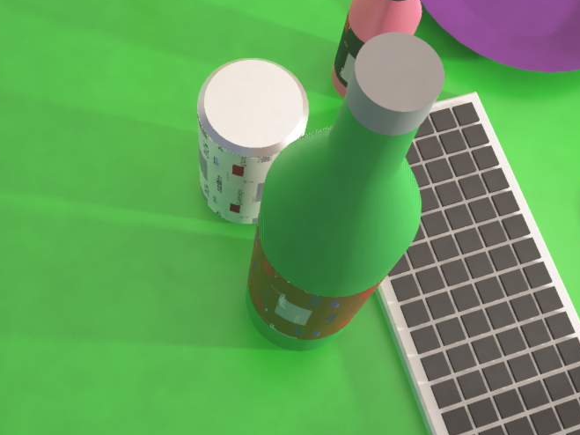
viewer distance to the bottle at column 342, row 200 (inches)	12.1
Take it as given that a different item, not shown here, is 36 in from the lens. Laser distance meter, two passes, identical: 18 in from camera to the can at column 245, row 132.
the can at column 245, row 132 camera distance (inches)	18
